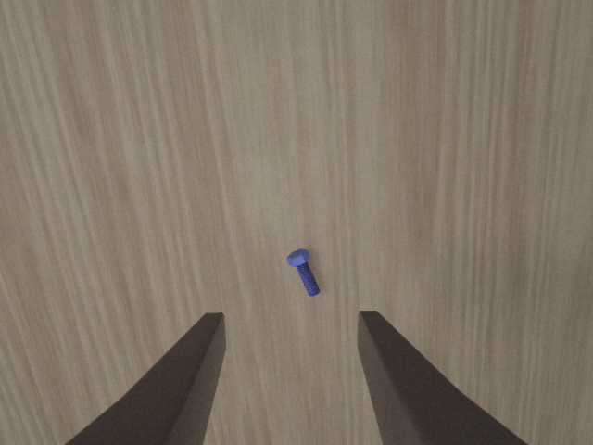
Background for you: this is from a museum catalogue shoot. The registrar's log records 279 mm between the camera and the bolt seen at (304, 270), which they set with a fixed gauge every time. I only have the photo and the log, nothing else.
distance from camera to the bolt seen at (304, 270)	279 mm
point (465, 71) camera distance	252 mm
